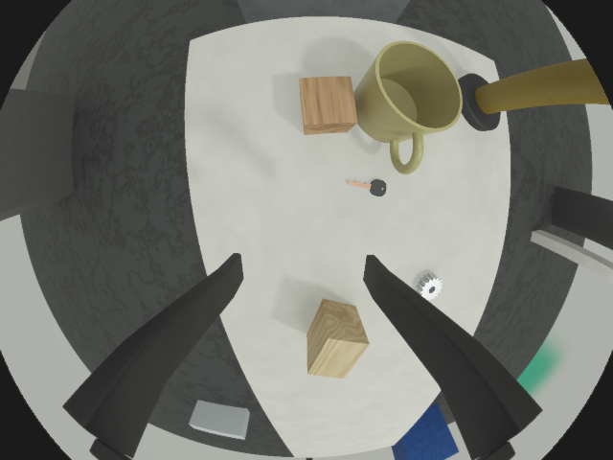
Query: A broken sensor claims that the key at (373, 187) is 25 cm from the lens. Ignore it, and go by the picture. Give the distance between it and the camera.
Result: about 22.3 cm
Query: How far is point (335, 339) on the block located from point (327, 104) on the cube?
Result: about 23 cm
